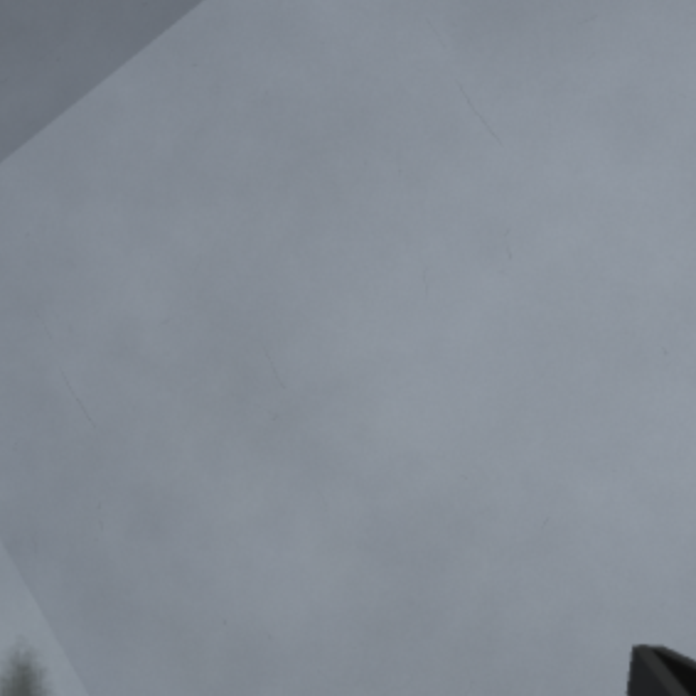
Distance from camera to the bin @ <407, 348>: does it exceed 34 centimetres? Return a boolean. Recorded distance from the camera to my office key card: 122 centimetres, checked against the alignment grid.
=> false
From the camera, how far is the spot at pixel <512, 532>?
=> 22 centimetres
